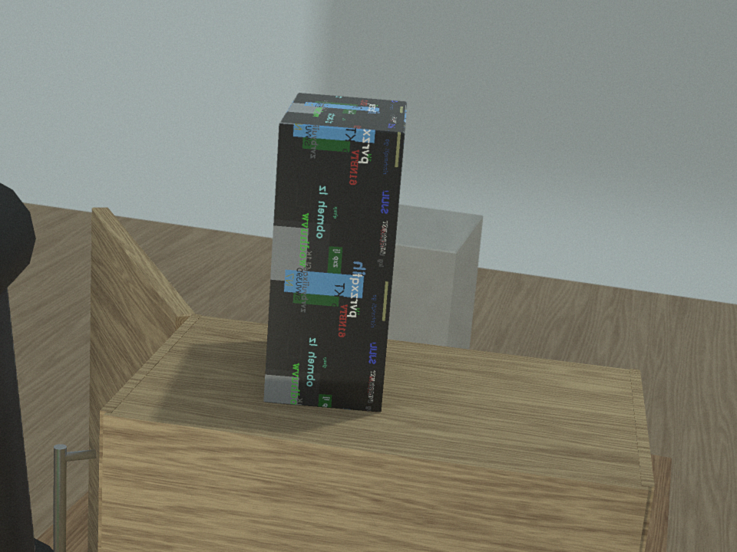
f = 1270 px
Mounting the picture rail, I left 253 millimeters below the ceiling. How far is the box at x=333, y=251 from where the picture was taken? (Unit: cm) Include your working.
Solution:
Actual size ≈ 17.7 cm
Edge pixels: (318, 406), (344, 96)
Size in the image = √((344 − 318)² + (406 − 96)²) = 311 px
Distance = focal length × actual size ÷ size in the image = 1270 × 17.7 ÷ 311 = 72.3 cm
